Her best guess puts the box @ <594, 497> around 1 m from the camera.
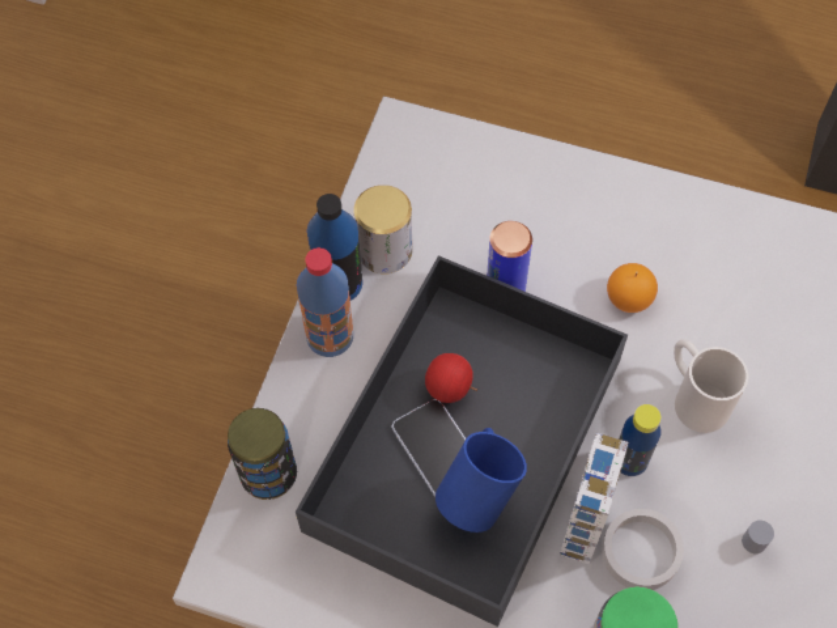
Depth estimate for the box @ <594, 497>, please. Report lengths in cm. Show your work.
Real size ≈ 3.6 cm
Edges: (577, 493), (609, 503)
Size in the image = √((609 - 577)² + (503 - 493)²) = 34 px
Focal length ≈ 1250 px
Distance from the camera = focal length · real size / size in the image = 1250 · 3.6 / 34 = 132.4 cm
